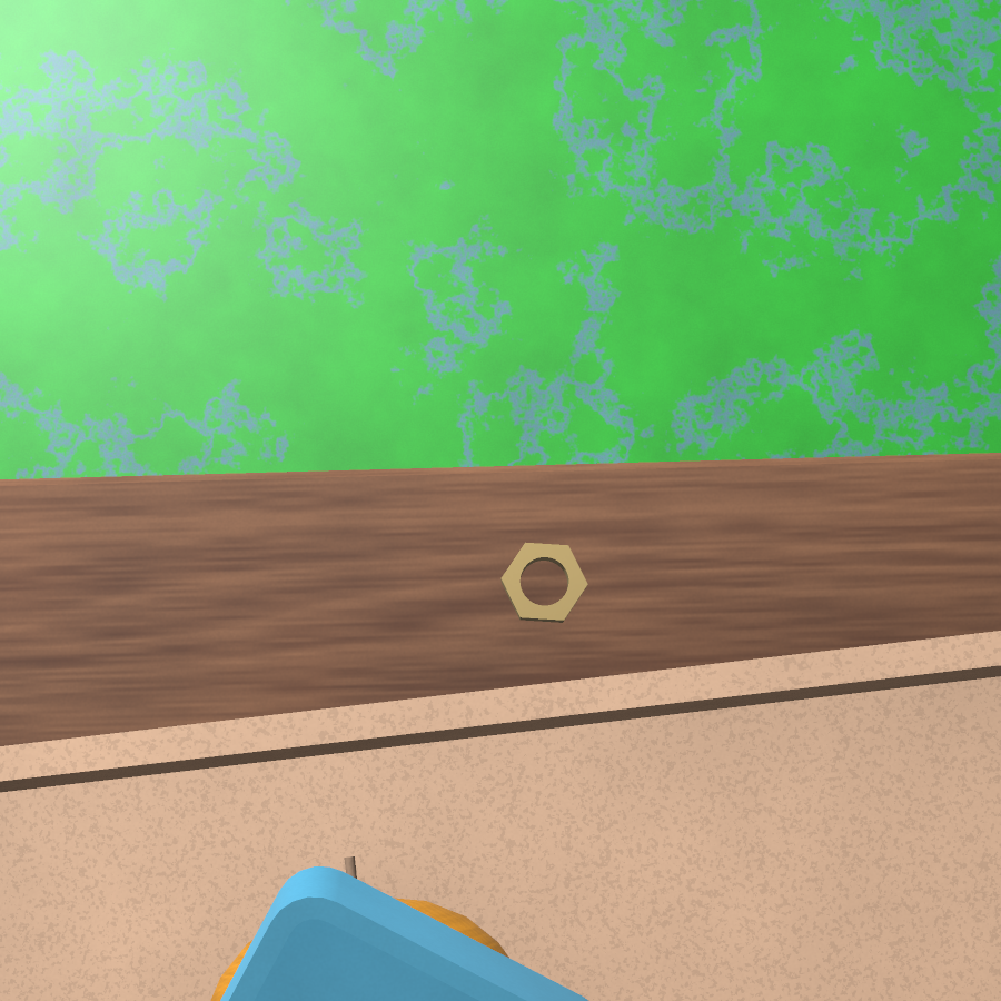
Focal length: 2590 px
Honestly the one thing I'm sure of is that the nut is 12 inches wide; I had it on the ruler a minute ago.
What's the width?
It looks closer to 0.7 inches, so I'd double-check that 12 inches.
